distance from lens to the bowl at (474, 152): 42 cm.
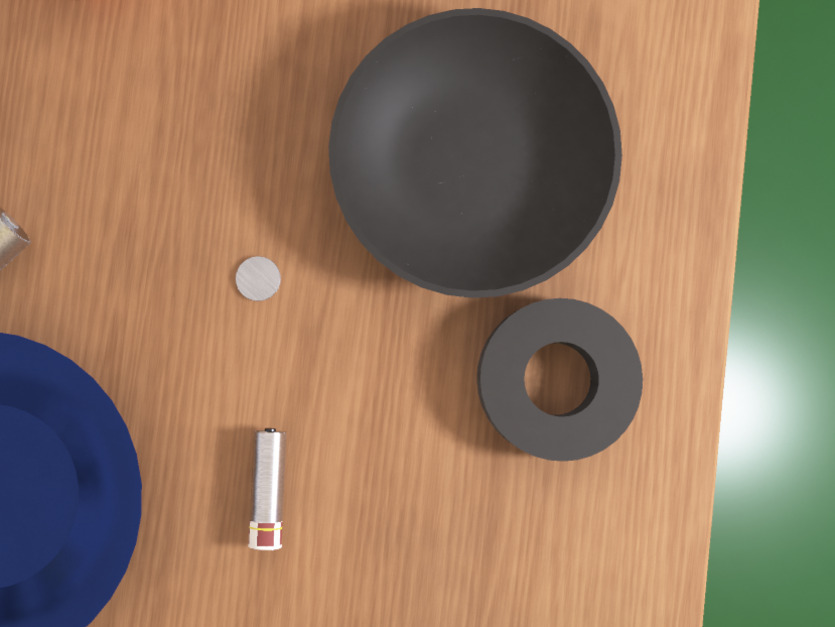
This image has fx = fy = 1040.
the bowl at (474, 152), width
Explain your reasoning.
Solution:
Distance ≈ 42.0 cm (your figure)
Opposite edges: (372, 49), (578, 255)
Size in the image = √((578 − 372)² + (255 − 49)²) = 291 px
Physical size = distance × size in the image ÷ focal length = 42.0 × 291 ÷ 1040 = 11.8 cm
